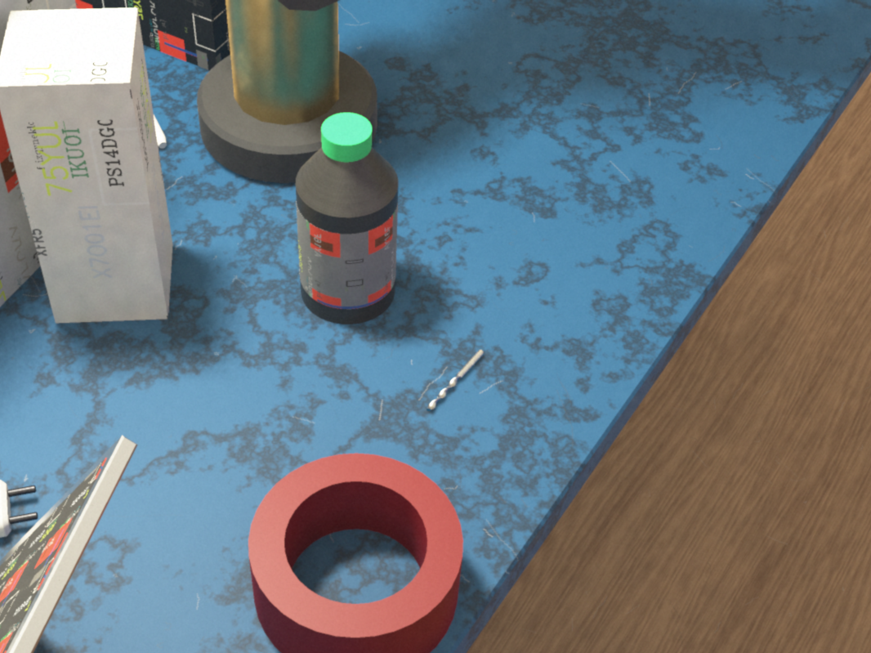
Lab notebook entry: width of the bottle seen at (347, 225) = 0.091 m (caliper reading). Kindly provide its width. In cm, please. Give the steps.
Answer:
True size ≈ 9.1 cm, as given
Answer: 9.1 cm
